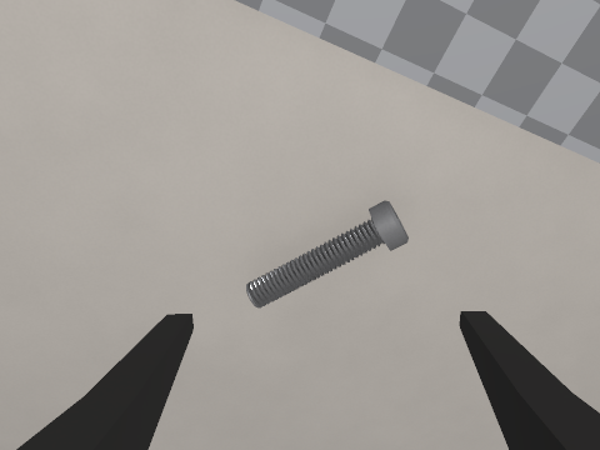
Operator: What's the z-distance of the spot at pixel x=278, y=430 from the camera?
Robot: 22.5 cm.
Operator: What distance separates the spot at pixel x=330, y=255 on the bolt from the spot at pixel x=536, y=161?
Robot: 7.5 cm.
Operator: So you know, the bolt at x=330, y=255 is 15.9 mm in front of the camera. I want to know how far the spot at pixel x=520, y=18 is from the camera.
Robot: 13.1 cm.
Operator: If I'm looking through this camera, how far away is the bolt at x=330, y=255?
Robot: I think there's been a mix-up: it looks like 15.9 cm, not 15.9 mm.
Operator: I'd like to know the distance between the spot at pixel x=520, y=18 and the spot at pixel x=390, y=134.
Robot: 4.7 cm.
